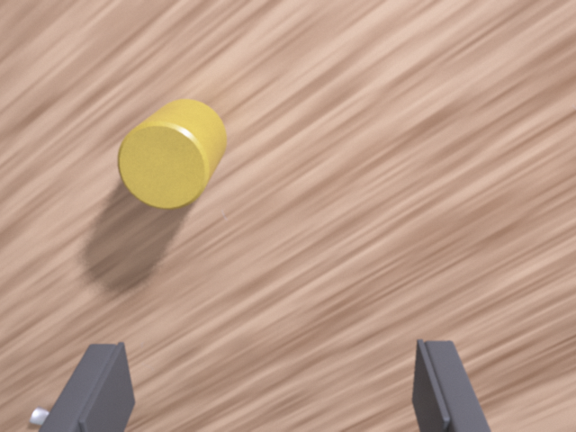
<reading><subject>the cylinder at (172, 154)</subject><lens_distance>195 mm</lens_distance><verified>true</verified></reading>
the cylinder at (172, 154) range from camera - 195 mm.
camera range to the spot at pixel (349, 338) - 279 mm.
